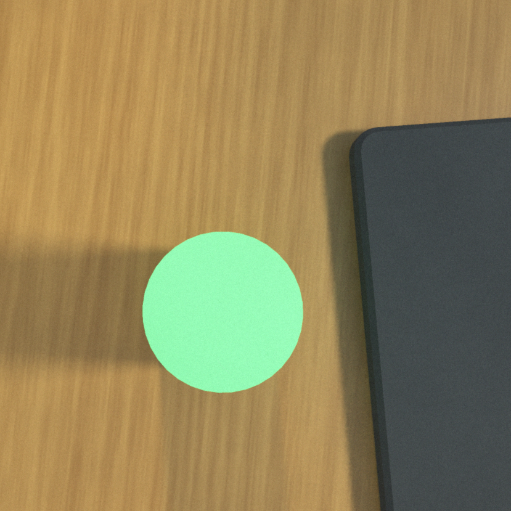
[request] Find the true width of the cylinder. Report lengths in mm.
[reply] about 40 millimetres
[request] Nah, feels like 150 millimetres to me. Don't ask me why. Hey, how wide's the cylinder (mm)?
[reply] about 40 millimetres
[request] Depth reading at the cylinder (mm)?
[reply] about 185 millimetres
